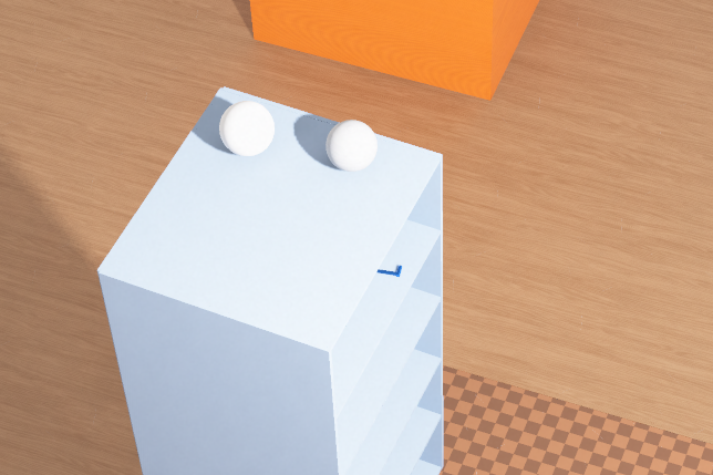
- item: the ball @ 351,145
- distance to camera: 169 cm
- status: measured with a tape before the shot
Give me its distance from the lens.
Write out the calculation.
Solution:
Distance = 169.0 cm, as given
So the depth is 169.0 cm.
